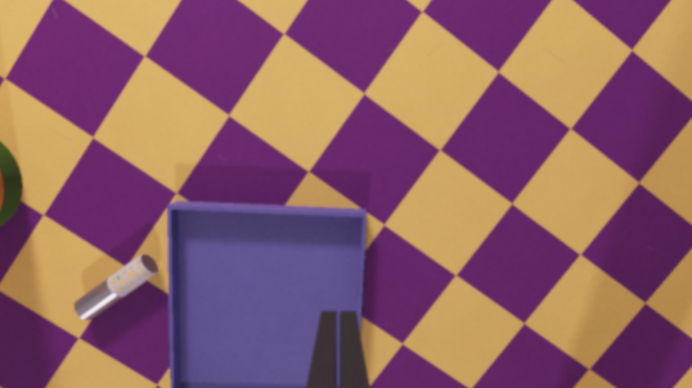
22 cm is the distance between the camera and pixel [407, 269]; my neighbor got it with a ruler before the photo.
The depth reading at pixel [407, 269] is 22 cm.
